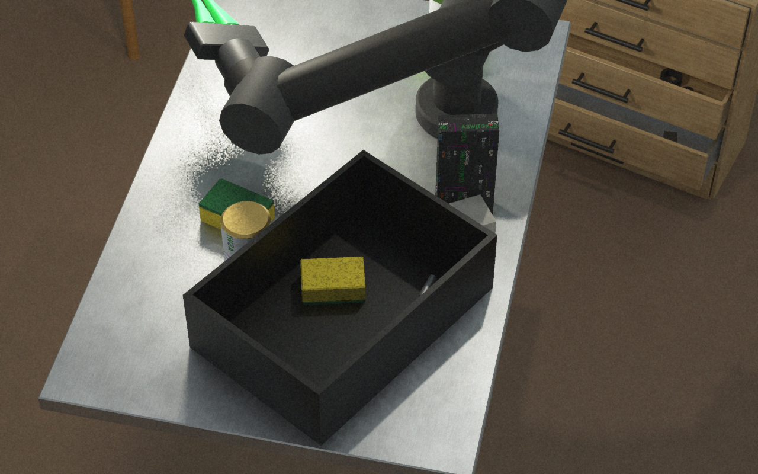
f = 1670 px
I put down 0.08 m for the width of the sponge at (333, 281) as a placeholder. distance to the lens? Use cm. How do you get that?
Real span ≈ 9.3 cm
Opposite edges: (301, 282), (364, 279)
Span in pixels = √((364 − 301)² + (282 − 279)²) = 63 px
Depth = focal length × real span ÷ span in pixels = 1670 × 9.3 ÷ 63 = 246.5 cm
